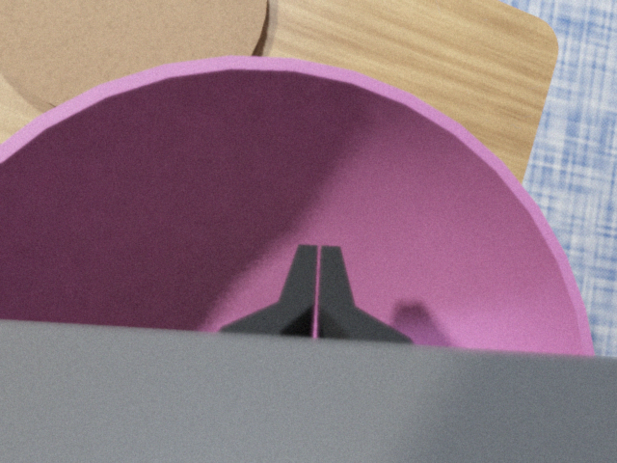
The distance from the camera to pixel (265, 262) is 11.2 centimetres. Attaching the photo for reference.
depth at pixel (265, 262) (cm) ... 11.2
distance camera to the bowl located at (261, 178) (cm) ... 10.1
